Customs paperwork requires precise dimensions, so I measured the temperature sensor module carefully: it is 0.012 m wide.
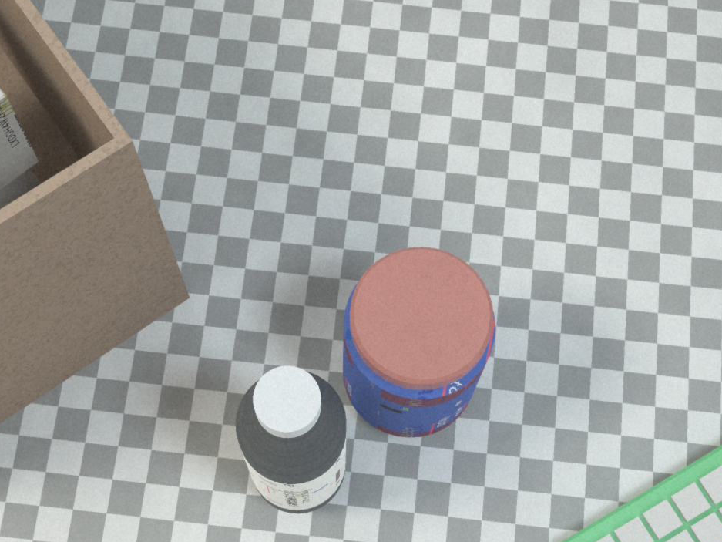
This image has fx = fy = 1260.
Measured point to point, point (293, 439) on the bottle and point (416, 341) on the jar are 0.08 m apart.
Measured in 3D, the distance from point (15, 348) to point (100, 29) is 0.25 m.
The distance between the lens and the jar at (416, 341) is 0.61 m.
